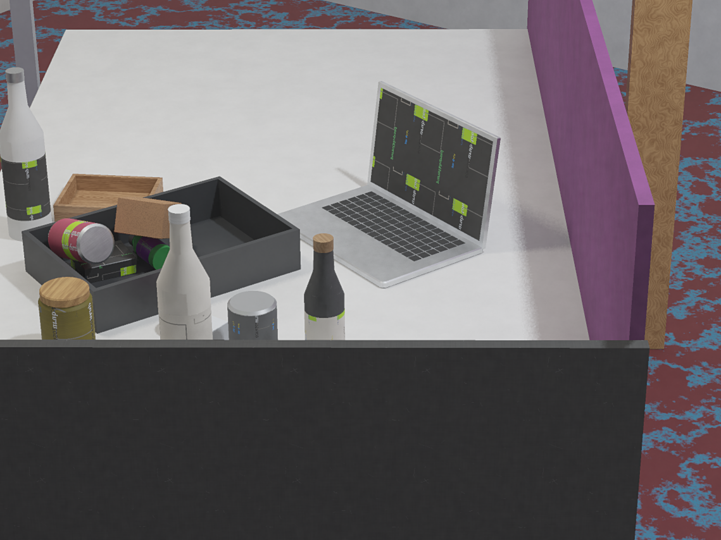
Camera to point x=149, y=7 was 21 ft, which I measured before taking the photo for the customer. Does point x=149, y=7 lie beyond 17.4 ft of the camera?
Yes
